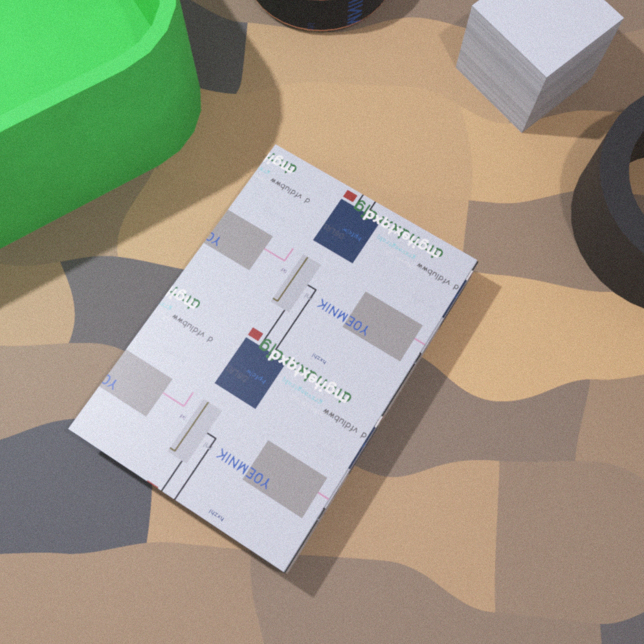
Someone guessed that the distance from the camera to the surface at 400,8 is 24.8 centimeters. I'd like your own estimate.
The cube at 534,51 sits 41.7 centimeters from the camera.
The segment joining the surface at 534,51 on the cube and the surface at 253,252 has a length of 16.7 centimeters.
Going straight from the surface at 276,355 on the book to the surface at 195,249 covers 8 centimeters.
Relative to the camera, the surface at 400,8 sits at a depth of 48.6 centimeters.
